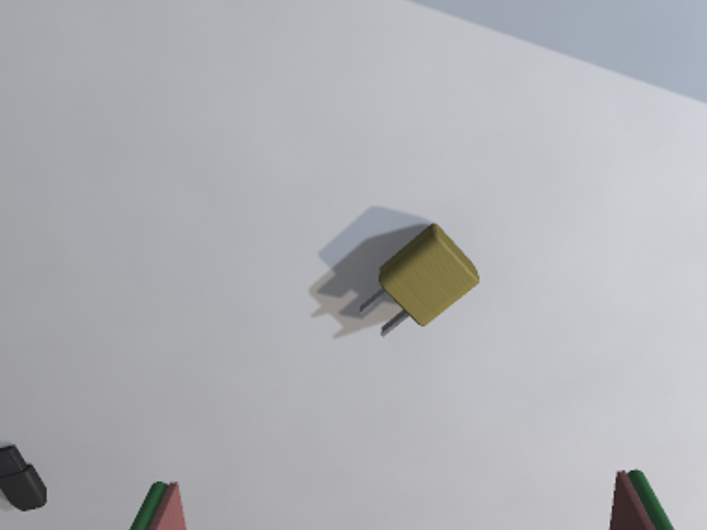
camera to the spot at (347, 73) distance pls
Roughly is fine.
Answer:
24 centimetres
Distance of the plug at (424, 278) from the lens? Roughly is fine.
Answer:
25 centimetres
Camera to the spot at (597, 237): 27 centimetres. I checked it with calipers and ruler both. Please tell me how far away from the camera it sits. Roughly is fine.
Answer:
27 centimetres
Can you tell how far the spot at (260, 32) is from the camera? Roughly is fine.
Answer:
25 centimetres
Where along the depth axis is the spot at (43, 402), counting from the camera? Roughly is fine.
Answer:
31 centimetres
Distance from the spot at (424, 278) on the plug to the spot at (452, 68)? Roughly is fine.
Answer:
8 centimetres
